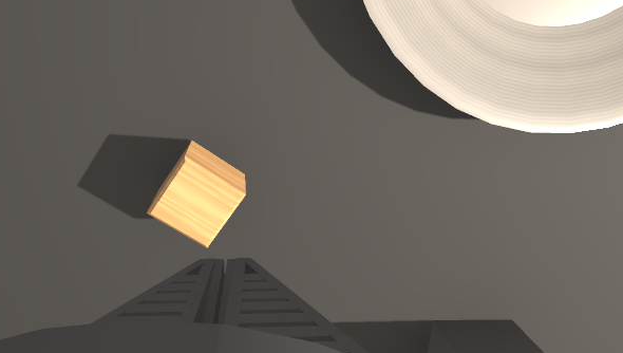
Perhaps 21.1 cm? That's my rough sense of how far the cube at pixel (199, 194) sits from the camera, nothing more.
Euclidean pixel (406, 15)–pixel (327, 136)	6 cm
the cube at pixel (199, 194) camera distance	16 cm
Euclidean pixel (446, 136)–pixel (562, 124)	4.5 cm
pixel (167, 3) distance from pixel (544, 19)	15.9 cm
